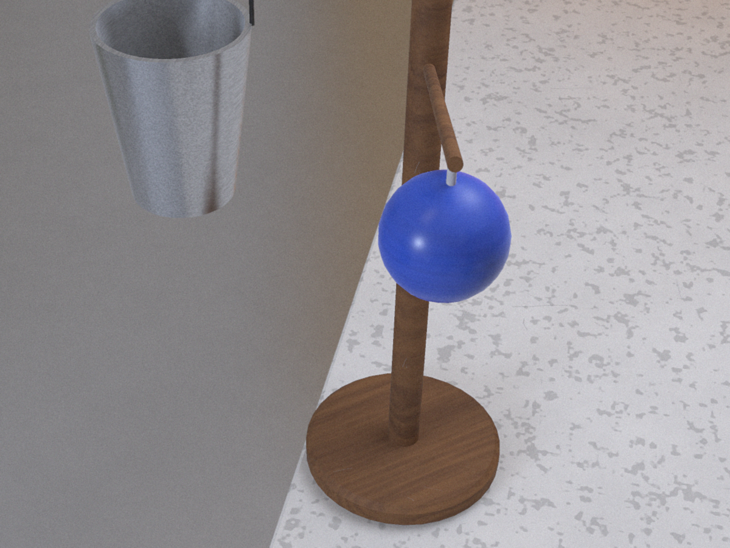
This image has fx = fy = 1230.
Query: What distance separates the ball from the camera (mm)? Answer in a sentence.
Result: The ball is at a depth of 373 mm.
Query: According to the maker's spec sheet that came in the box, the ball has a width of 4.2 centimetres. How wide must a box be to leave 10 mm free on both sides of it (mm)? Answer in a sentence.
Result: It works out to 62 mm.
